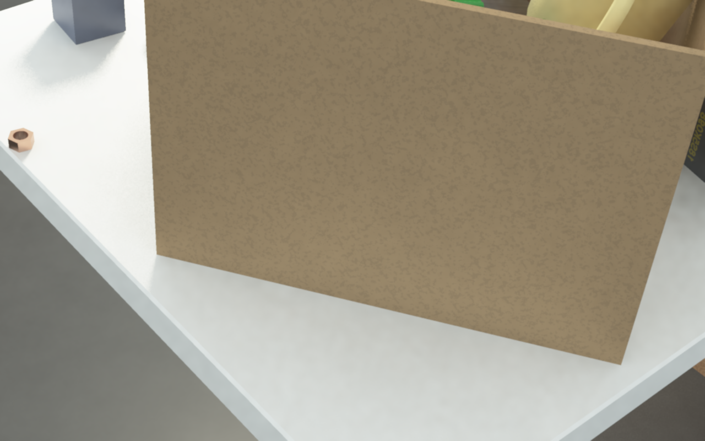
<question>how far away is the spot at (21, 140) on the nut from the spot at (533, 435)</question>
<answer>41.1 centimeters</answer>
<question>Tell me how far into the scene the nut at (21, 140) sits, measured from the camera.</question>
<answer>85 centimeters</answer>
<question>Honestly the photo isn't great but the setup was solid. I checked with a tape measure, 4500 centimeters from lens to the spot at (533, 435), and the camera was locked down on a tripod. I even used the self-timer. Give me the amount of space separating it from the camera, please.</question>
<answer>4500 centimeters can't be right. It looks like about 69.1 centimeters.</answer>
